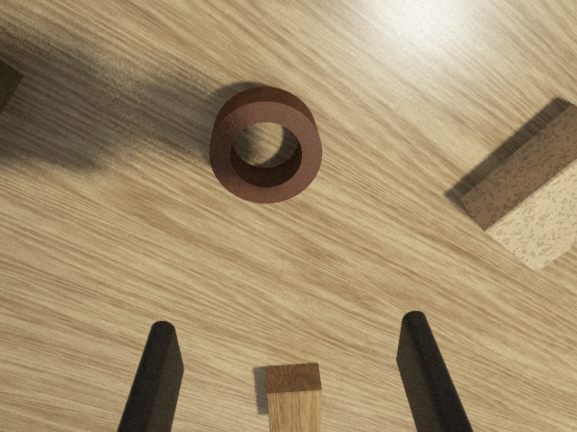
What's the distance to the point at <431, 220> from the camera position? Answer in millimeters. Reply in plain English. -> Around 242 mm.
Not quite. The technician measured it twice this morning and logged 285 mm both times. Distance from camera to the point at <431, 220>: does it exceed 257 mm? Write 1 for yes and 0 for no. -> 1
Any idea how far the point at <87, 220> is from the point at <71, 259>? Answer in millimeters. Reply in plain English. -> I get 35 mm.
